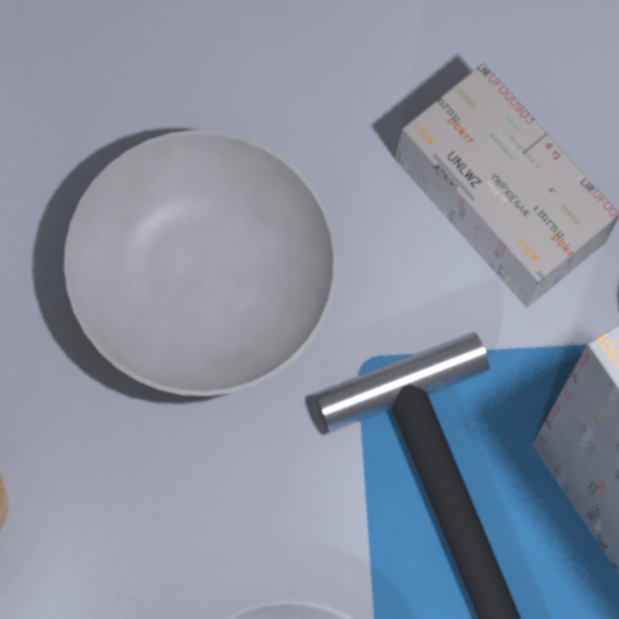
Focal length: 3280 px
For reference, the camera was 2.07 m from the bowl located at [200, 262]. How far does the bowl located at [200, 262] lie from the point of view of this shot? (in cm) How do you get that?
Distance = 207.0 cm, as given
So the depth is 207.0 cm.
